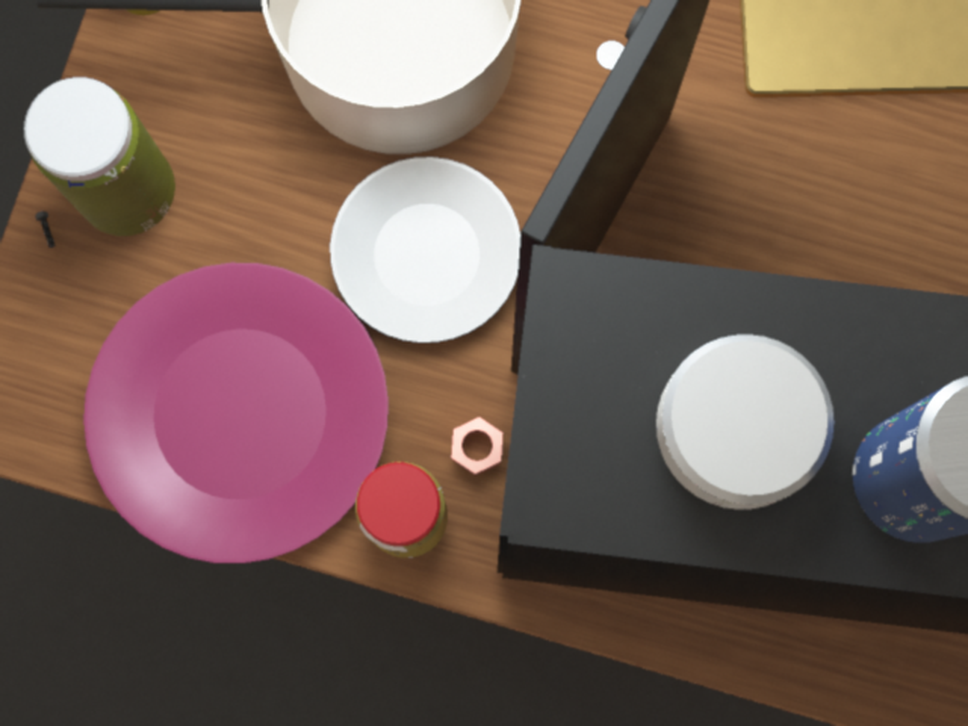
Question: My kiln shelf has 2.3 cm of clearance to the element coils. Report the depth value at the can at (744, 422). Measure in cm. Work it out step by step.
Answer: Physical size ≈ 8.7 cm
Endpoints: (682, 484), (806, 360)
Size in the image = √((806 - 682)² + (484 - 360)²) = 175 px
Focal length ≈ 1450 px
Depth = focal length × physical size / size in the image = 1450 × 8.7 / 175 = 72.1 cm
